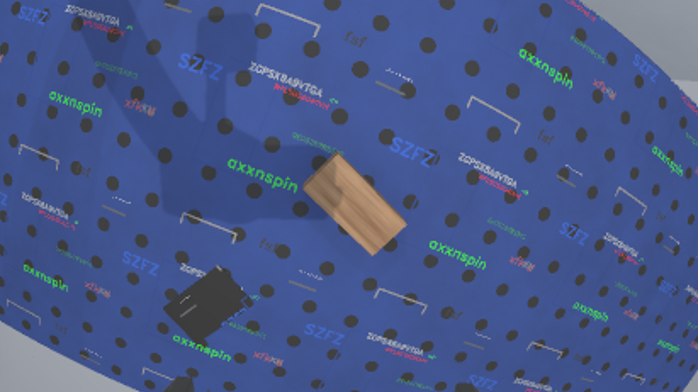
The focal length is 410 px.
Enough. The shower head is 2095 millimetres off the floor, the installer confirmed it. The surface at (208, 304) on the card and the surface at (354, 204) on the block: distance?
182 millimetres
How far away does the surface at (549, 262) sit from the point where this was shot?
404 millimetres
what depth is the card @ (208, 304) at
390 millimetres
